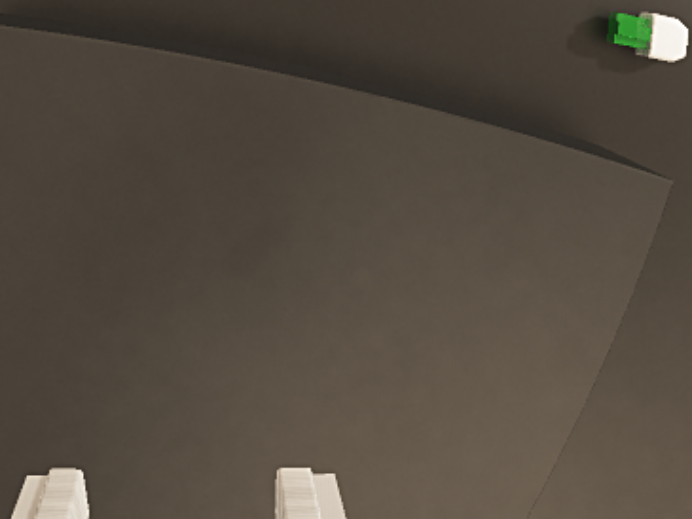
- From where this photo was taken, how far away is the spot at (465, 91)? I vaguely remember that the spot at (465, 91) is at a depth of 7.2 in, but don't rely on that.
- 9.6 in.
